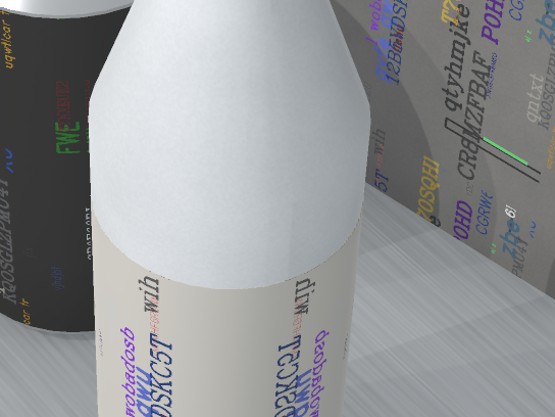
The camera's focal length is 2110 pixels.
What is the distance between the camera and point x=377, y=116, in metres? About 0.611 metres.
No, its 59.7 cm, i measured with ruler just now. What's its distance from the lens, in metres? 0.597 metres.
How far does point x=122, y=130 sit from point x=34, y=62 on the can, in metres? Straight line: 0.085 metres.
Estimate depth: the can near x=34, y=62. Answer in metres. That's 0.499 metres.
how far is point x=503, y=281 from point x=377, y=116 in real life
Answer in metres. 0.058 metres
